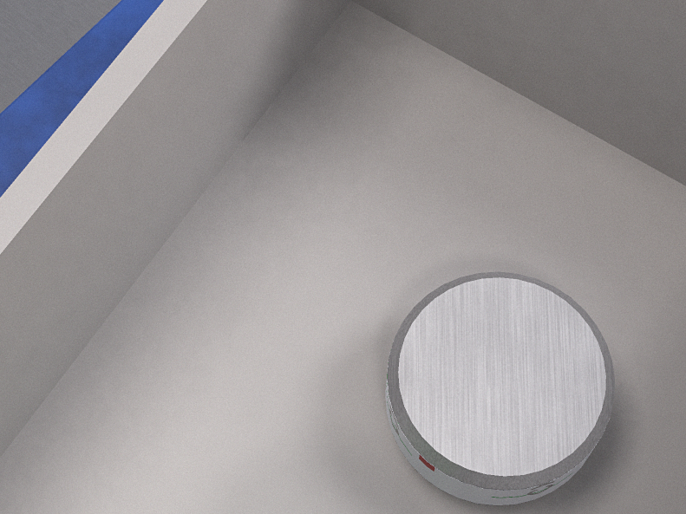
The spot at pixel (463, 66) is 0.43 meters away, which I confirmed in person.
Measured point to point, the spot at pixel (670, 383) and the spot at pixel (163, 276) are 0.15 meters apart.
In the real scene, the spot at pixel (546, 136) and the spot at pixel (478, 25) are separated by 0.041 meters, point to point.
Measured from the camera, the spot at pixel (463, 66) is 0.43 meters away.
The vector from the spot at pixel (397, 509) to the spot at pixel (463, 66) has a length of 0.142 meters.
